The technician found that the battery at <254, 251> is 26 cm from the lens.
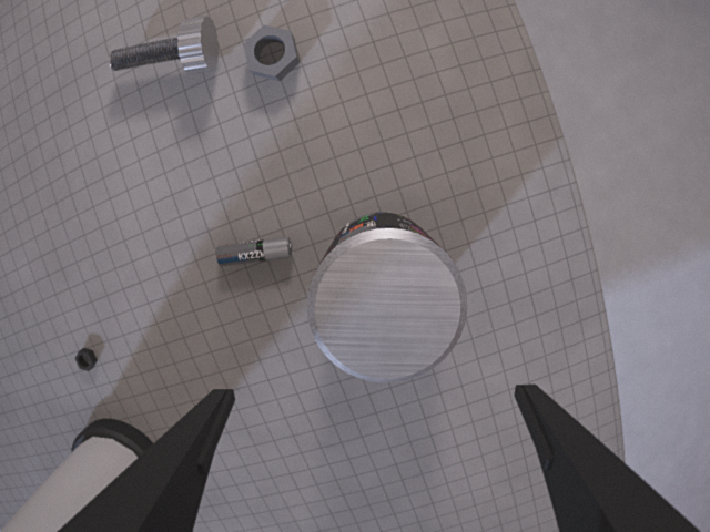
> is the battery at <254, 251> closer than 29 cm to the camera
yes
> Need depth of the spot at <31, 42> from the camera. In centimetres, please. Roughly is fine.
about 25 cm
